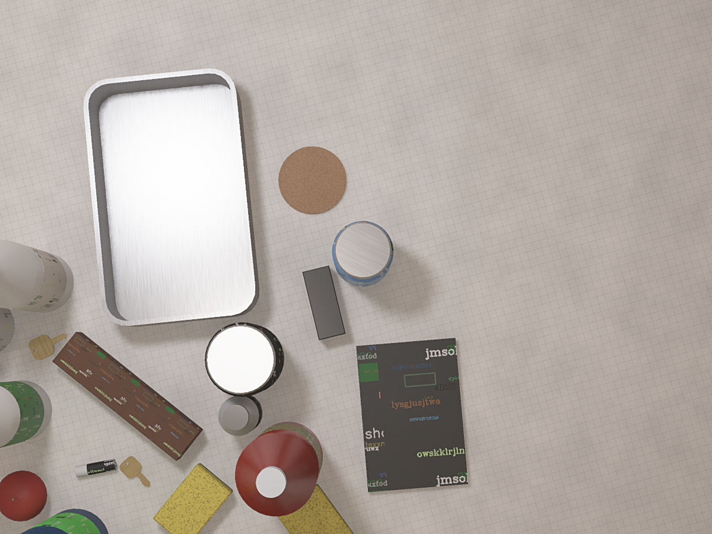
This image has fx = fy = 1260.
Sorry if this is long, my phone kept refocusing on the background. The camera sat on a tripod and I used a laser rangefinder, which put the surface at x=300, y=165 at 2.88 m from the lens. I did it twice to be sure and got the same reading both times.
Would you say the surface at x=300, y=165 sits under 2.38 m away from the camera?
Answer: no
